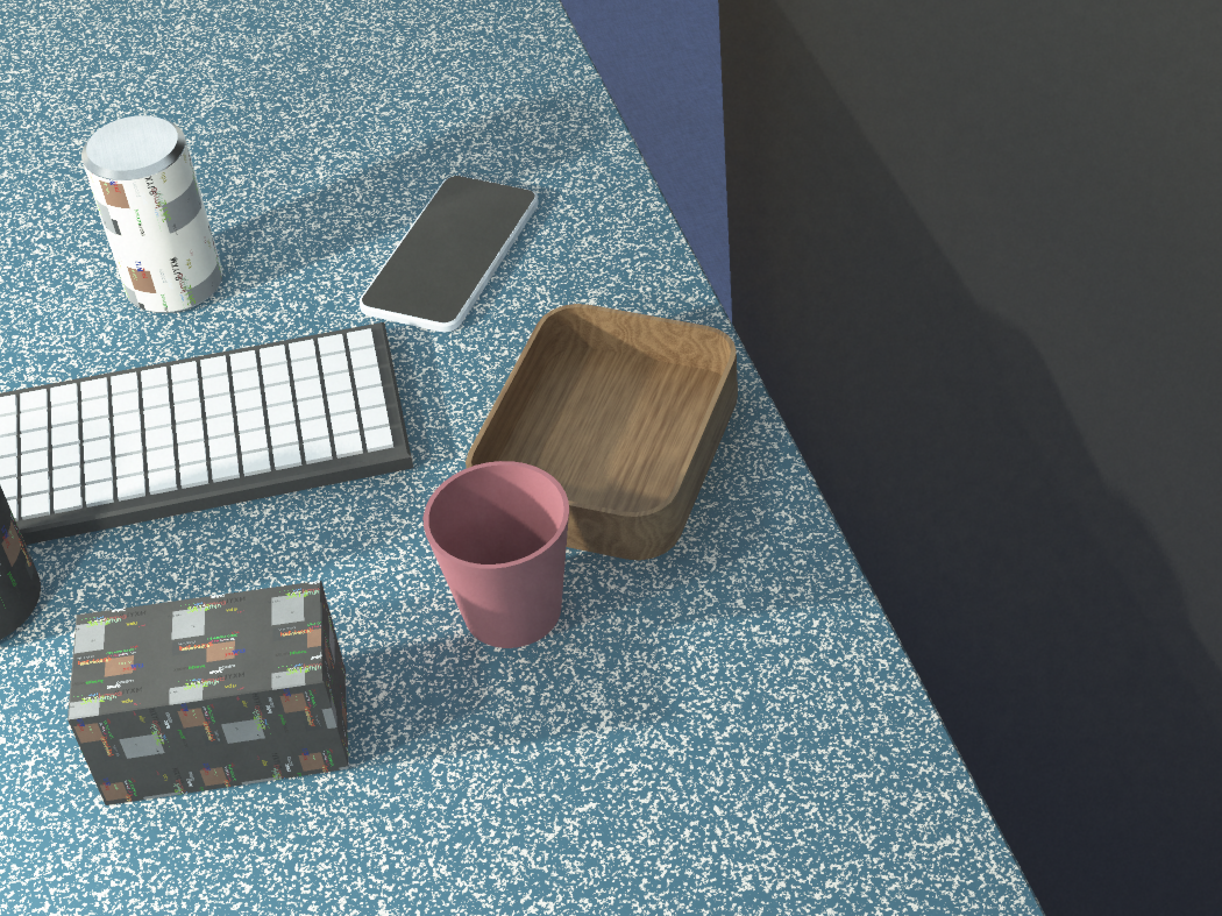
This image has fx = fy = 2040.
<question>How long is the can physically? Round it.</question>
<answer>0.13 m</answer>
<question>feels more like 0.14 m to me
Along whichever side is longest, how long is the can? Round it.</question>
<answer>0.13 m</answer>
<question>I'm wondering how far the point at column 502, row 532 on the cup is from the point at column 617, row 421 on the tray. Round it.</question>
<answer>0.14 m</answer>
